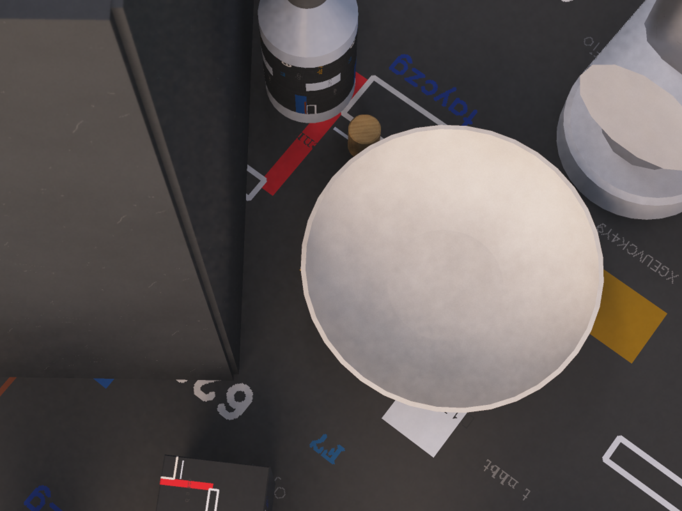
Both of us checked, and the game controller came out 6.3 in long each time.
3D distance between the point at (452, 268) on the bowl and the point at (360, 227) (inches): 2.7
